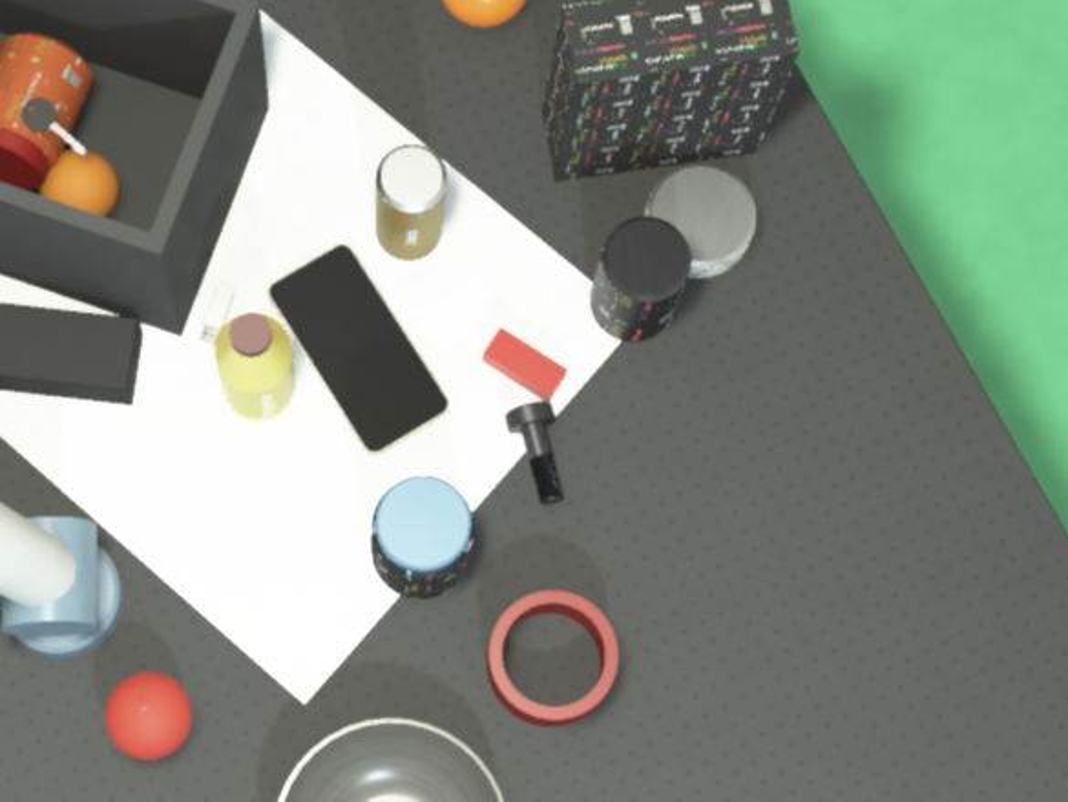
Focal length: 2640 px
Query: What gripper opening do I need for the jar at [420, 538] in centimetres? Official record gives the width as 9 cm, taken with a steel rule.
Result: 9 cm
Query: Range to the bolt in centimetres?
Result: ~250 cm
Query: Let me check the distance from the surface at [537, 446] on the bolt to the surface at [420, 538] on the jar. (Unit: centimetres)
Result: ~19 cm
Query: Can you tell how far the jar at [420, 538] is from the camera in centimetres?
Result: ~236 cm
